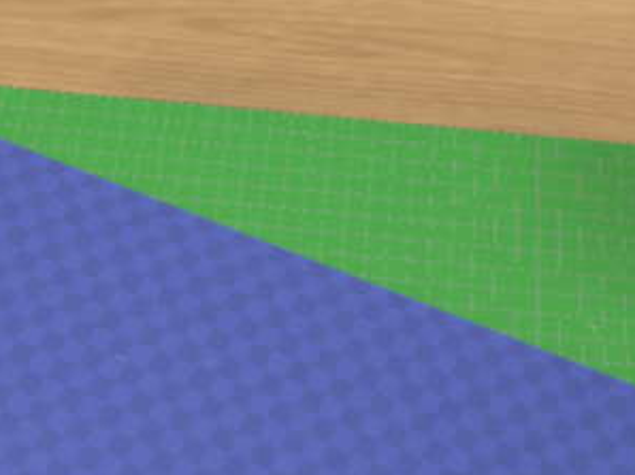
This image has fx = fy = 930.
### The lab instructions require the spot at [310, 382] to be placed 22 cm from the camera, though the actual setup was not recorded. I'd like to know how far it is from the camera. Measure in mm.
406

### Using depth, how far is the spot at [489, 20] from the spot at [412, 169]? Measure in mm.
831

